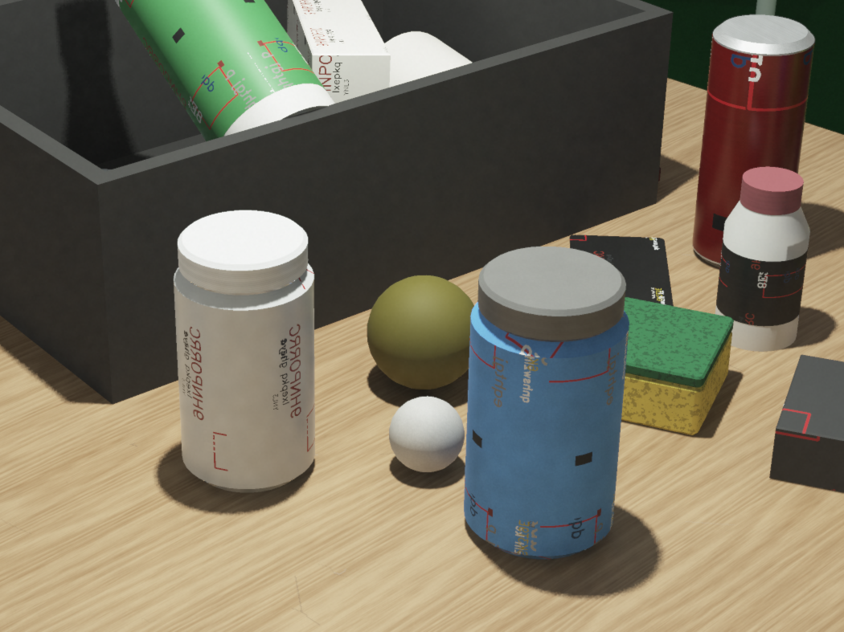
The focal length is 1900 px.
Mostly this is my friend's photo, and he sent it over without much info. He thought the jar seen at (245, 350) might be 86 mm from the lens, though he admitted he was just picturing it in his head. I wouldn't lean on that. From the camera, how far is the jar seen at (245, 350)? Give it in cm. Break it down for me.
True size ≈ 12.8 cm
Edges: (243, 210), (245, 492)
Size in the image = sqrt((245 - 243)^2 + (492 - 210)^2) = 282 px
Depth = focal length * true size / size in the image = 1900 * 12.8 / 282 = 86.2 cm
